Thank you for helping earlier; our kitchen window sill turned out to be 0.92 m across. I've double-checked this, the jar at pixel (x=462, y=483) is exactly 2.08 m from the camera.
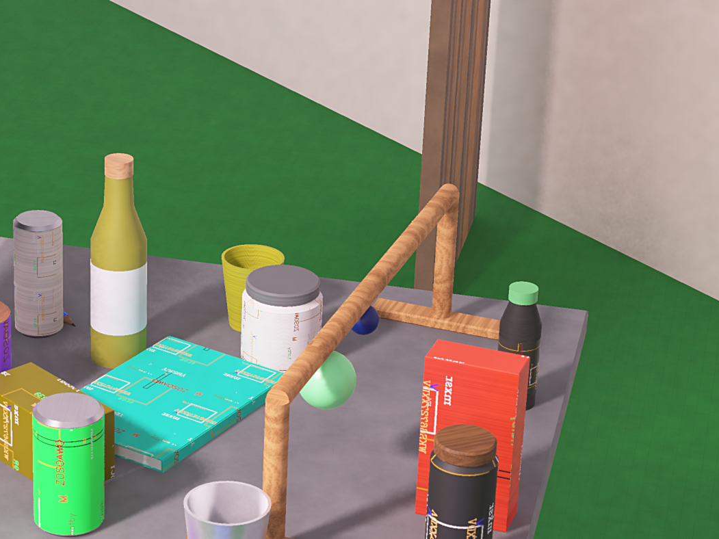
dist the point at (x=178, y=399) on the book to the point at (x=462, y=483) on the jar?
0.45 m
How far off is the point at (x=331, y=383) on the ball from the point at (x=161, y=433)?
0.23 m
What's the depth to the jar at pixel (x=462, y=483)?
2.08 m
